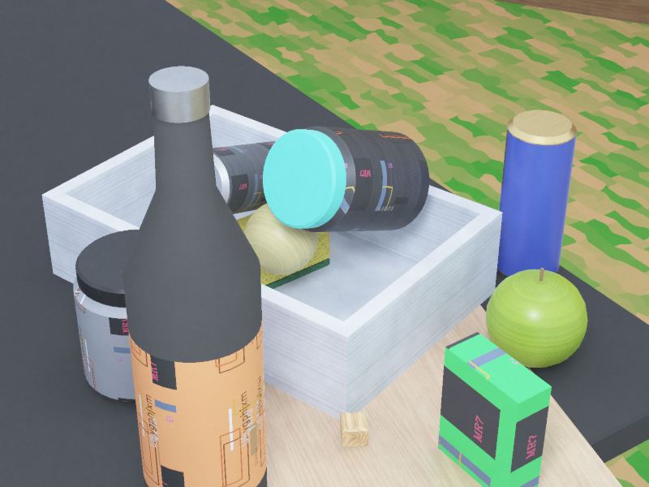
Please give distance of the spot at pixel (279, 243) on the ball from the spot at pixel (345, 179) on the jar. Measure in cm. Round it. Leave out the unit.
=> 8
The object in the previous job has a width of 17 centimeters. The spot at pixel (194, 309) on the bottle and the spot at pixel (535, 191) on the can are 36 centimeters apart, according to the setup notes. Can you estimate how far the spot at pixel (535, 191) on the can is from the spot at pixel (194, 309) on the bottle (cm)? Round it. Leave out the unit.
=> 36
